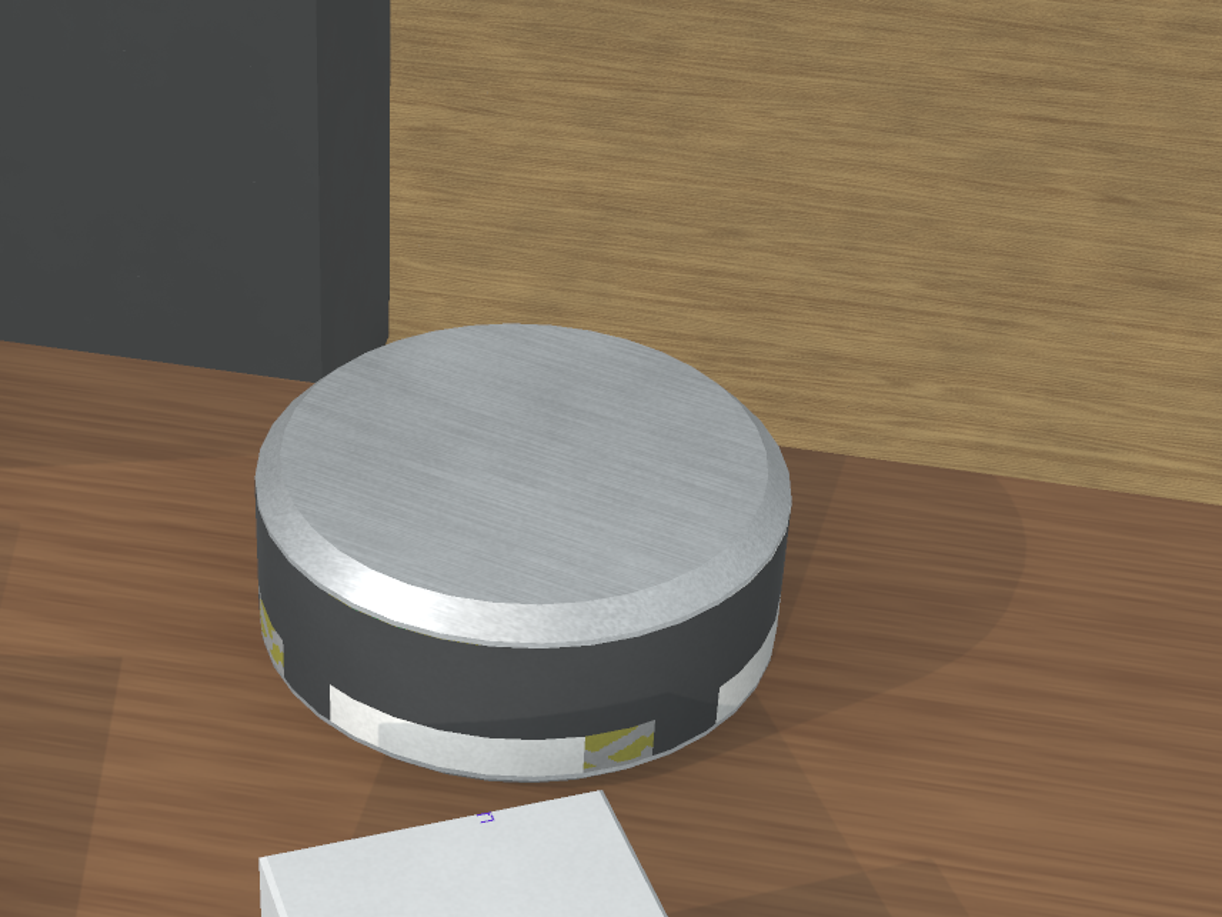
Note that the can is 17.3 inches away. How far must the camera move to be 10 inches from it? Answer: 7.3 inches
